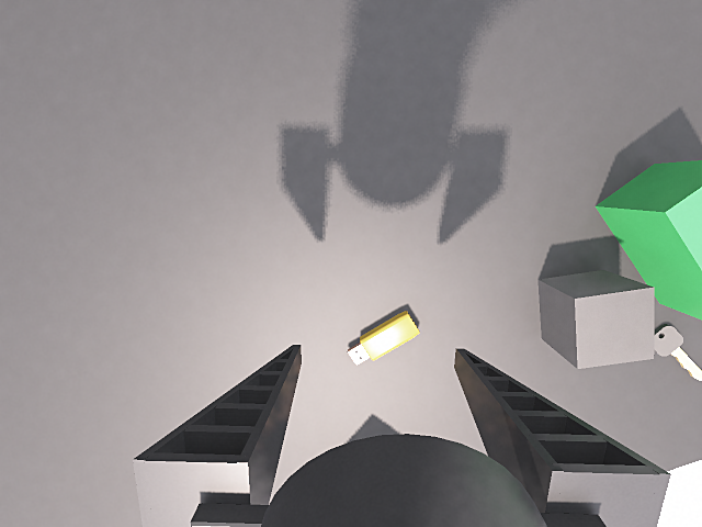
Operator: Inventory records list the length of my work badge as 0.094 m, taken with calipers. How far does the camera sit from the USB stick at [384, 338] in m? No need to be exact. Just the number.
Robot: 0.25
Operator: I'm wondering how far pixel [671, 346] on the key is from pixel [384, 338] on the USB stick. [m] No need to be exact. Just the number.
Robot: 0.2
